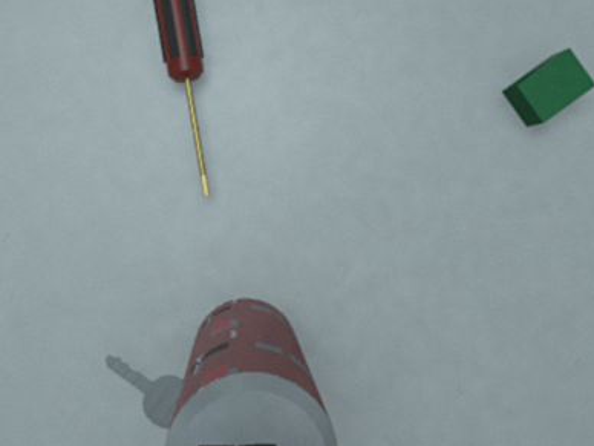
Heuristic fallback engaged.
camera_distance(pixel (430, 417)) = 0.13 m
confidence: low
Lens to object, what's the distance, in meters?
About 0.323 m
